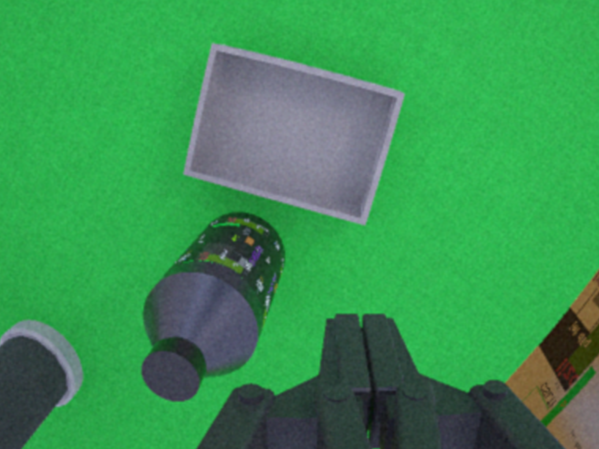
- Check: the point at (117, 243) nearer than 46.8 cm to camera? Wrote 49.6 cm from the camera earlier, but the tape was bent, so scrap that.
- Yes.
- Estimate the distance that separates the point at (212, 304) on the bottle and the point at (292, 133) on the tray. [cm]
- Approx. 14.7 cm.
